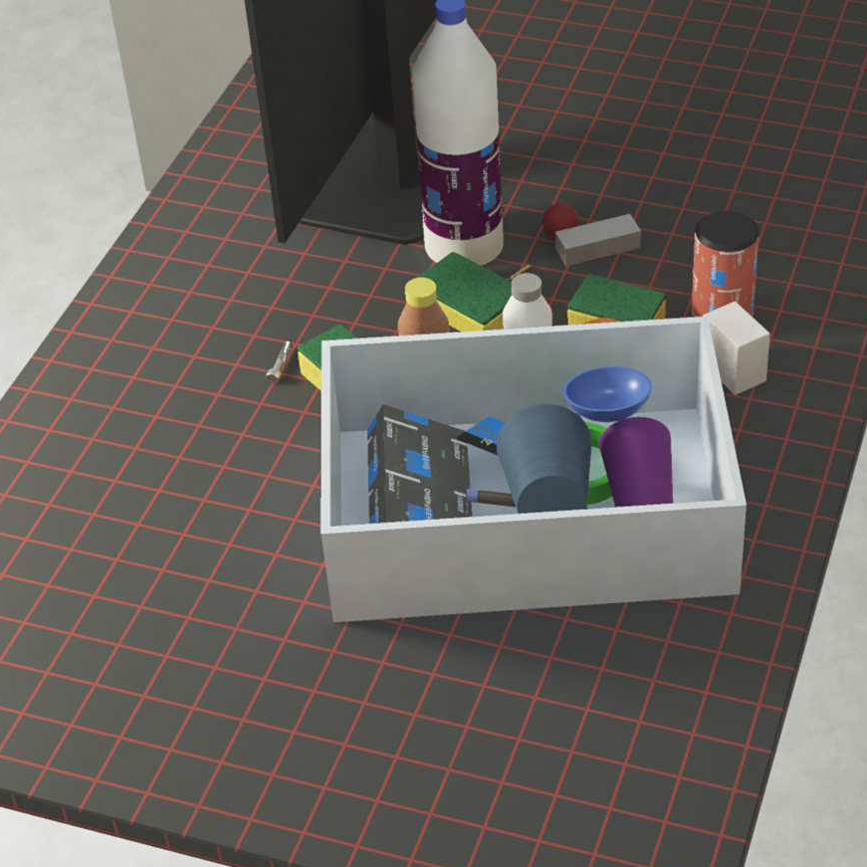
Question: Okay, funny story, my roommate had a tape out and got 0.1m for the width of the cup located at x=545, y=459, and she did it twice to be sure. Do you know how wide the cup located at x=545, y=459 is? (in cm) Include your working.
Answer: True size ≈ 10.0 cm, as given
No estimate is needed, so the answer is 10.0 cm.
